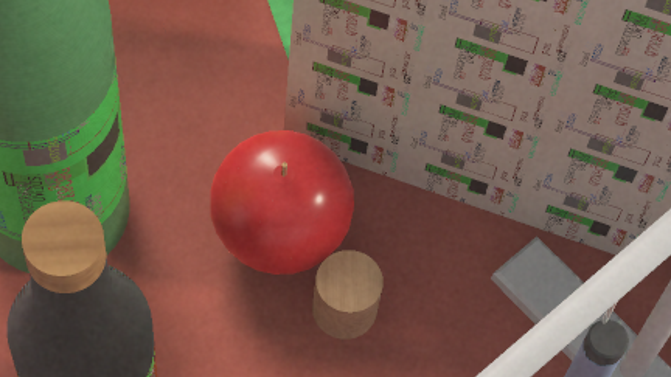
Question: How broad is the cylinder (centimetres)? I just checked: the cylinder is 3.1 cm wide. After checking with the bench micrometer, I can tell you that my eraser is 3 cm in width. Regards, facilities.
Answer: 3.1

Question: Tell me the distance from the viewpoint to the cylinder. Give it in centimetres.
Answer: 92.2

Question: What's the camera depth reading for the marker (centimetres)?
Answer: 74.7

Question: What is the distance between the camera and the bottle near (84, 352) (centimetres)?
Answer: 77.1

